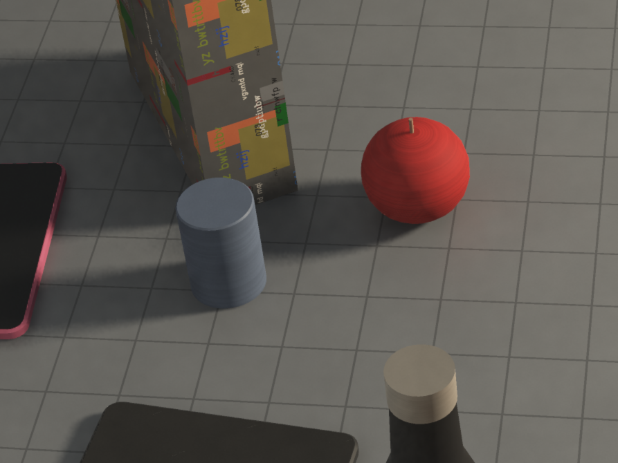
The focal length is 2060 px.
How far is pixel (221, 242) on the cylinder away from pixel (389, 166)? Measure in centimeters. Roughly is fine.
11 cm
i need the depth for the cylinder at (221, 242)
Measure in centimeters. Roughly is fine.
120 cm
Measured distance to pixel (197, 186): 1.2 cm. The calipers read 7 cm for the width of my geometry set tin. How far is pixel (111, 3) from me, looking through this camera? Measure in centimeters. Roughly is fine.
148 cm
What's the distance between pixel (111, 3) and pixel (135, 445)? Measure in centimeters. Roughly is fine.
43 cm
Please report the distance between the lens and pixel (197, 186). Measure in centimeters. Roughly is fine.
About 122 cm, going by the photo. Is 1.2 cm a typo?
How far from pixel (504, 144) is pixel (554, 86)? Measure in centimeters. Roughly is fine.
7 cm
